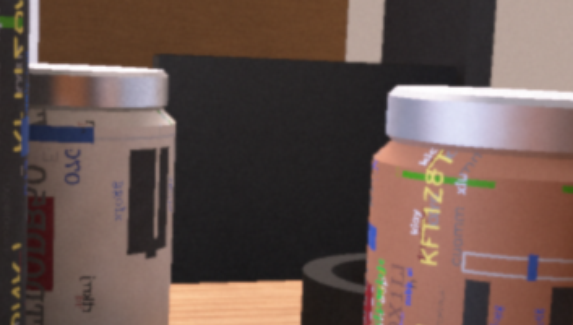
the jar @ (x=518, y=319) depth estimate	0.281 m
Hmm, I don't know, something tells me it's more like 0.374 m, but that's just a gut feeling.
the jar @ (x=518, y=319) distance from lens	0.281 m
